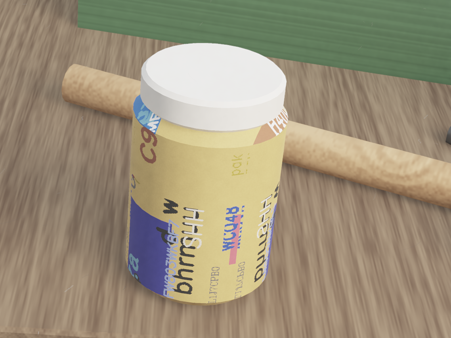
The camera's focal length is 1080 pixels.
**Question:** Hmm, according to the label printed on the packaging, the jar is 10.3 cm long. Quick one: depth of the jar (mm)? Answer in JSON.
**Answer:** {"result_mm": 395}

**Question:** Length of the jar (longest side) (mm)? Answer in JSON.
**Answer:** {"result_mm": 103}

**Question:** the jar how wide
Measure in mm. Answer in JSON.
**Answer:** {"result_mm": 58}

